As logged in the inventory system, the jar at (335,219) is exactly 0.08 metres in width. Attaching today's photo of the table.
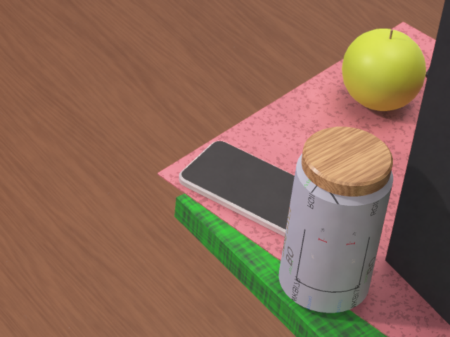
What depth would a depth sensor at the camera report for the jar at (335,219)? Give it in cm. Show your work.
True size ≈ 8.0 cm (as stated)
Edges: (289, 211), (382, 227)
Size in the image = sqrt((382 - 289)^2 + (227 - 211)^2) = 94 px
Focal length ≈ 1420 px
Depth = focal length * true size / size in the image = 1420 * 8.0 / 94 = 120.9 cm
